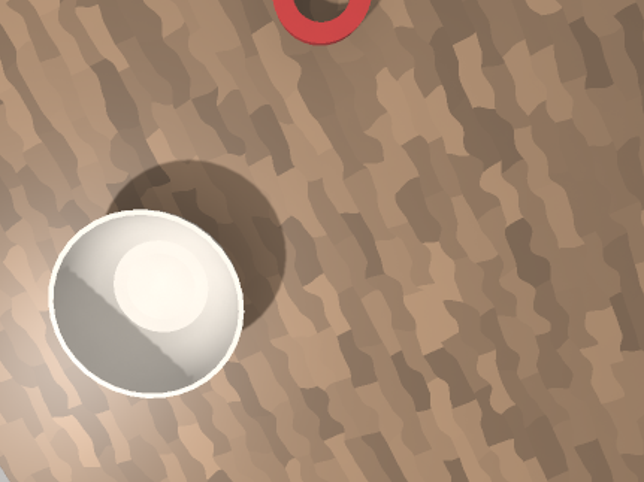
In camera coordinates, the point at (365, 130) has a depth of 0.372 meters.
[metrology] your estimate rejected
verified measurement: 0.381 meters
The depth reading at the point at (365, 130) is 0.381 meters.
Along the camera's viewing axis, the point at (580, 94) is 0.379 meters out.
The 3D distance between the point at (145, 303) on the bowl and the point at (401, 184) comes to 0.181 meters.
